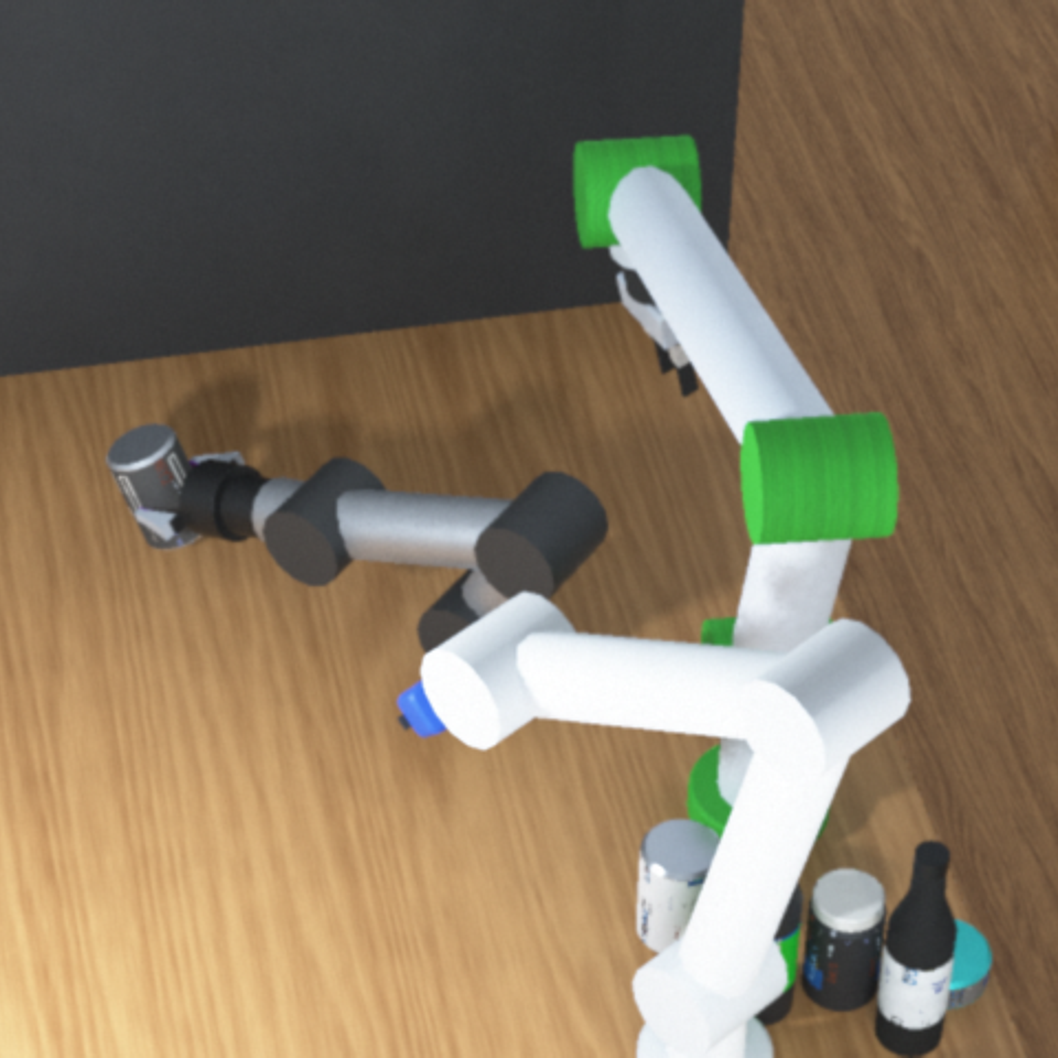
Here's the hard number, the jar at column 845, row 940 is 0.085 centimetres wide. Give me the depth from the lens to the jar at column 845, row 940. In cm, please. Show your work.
0.085 centimetres can't be right, so I'll go by the picture.
True span ≈ 6.5 cm
Opposite edges: (807, 936), (882, 944)
Span in the image = √((882 - 807)² + (944 - 936)²) = 75 px
Focal length ≈ 3420 px
Depth = focal length × true span / span in the image = 3420 × 6.5 / 75 = 296.4 cm
